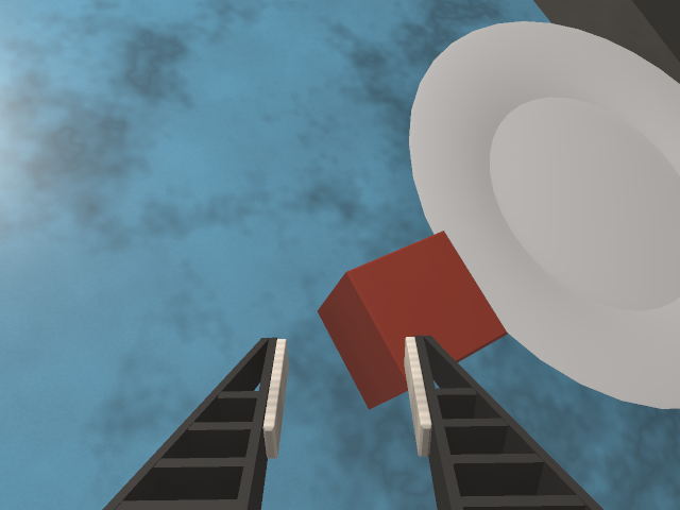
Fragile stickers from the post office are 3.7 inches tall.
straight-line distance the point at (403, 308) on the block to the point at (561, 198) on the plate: 6.1 inches.
